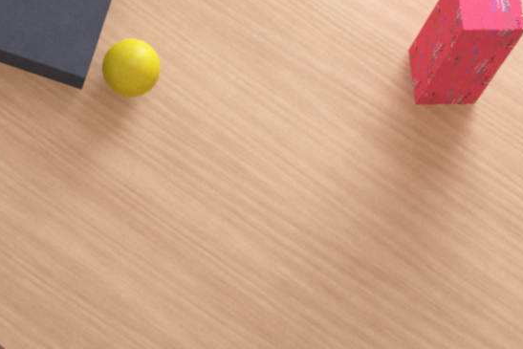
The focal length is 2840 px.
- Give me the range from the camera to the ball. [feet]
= 10.5
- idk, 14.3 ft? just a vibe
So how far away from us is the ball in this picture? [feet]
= 10.5
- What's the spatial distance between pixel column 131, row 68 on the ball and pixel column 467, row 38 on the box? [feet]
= 1.2
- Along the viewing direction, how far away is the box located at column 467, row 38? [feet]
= 10.3
